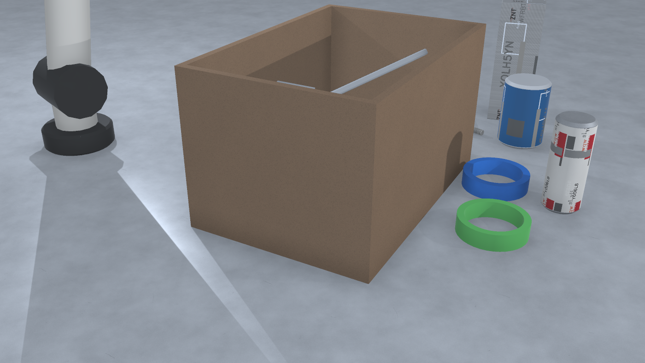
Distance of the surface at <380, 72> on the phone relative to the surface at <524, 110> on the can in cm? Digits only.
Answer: 32.5
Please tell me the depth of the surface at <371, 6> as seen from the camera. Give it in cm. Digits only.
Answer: 204.5
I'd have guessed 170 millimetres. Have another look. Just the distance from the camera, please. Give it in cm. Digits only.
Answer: 204.5
